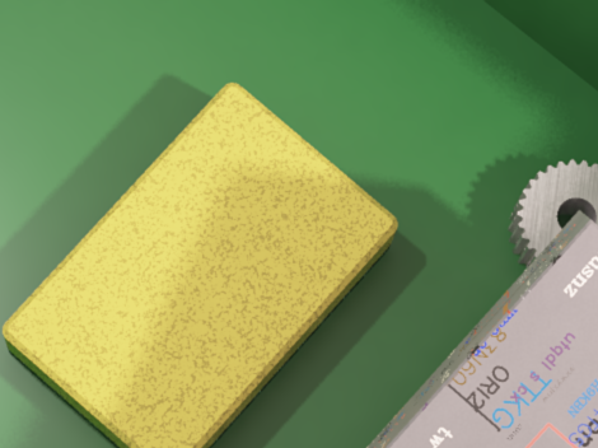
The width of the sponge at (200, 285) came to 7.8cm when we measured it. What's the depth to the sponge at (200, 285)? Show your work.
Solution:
Real span = 7.8 cm (from the question)
Edges: (113, 205), (287, 361)
Span in the image = √((287 − 113)² + (361 − 205)²) = 234 px
Focal length ≈ 2250 px
Depth = focal length × real span / span in the image = 2250 × 7.8 / 234 = 75.0 cm
